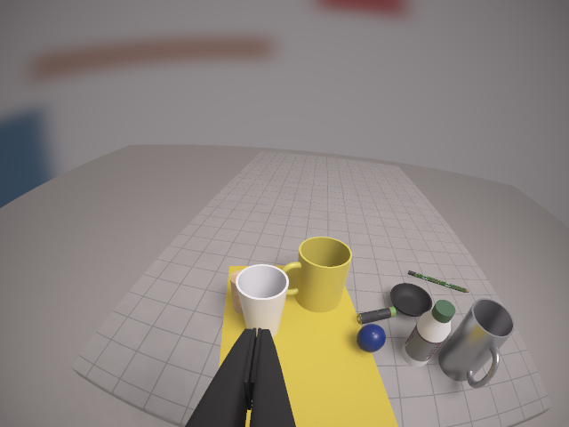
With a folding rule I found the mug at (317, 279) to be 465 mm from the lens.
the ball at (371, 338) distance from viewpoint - 389 mm
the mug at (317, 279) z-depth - 465 mm
